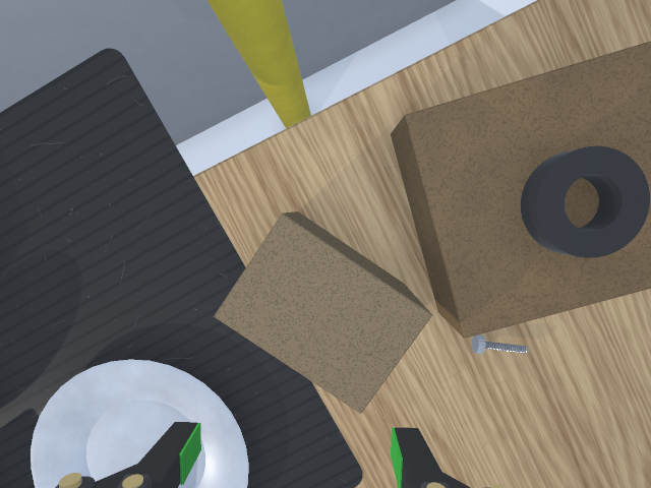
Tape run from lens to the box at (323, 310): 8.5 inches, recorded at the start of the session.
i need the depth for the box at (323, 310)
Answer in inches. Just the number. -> 8.5
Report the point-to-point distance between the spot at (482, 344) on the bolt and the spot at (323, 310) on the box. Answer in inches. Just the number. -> 6
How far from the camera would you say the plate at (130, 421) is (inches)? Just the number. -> 12.6
